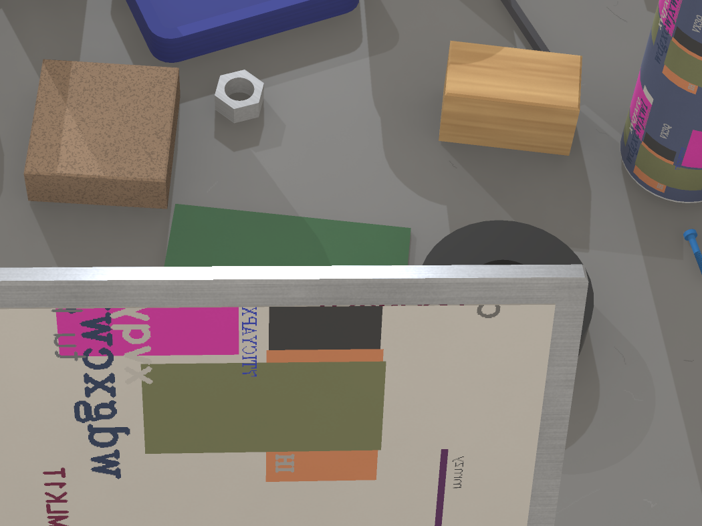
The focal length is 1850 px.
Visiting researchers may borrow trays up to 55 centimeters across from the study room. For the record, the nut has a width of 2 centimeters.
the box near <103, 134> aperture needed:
5.6 centimeters
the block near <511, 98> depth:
74.7 centimeters
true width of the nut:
2 centimeters
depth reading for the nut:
77.4 centimeters
